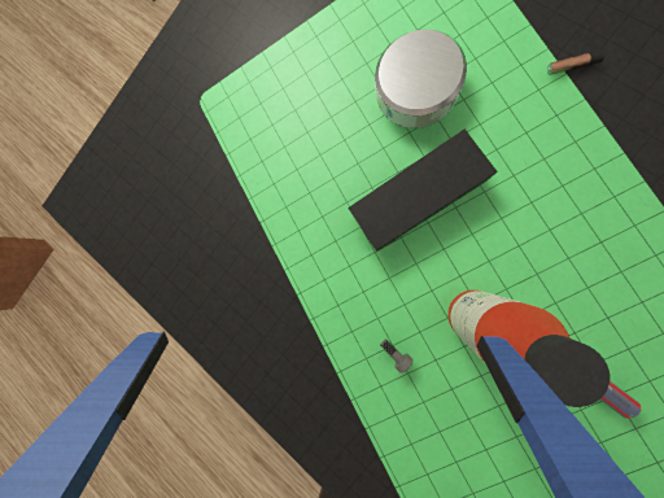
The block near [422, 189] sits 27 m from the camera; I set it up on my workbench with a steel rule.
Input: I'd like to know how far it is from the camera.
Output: Roughly 27.4 cm. The 27 m figure must have the wrong number or unit.
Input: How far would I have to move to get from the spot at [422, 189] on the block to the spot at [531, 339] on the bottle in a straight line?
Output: That's roughly 15.8 cm.
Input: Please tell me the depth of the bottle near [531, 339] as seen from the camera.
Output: It's about 15.7 cm away.
